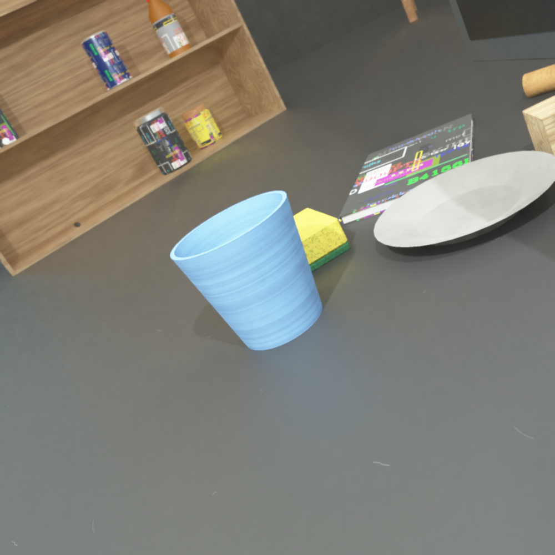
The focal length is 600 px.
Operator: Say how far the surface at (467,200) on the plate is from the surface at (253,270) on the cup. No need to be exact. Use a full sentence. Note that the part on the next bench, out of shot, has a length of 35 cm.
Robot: The vector from the surface at (467,200) on the plate to the surface at (253,270) on the cup has a length of 19 cm.
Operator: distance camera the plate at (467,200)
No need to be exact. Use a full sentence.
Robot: The z-distance from the camera to the plate at (467,200) is 47 cm.
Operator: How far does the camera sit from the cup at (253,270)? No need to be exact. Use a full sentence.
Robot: The camera is separated from the cup at (253,270) by 38 cm.
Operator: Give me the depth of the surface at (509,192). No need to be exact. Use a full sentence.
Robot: The camera sees the surface at (509,192) at a depth of 44 cm.
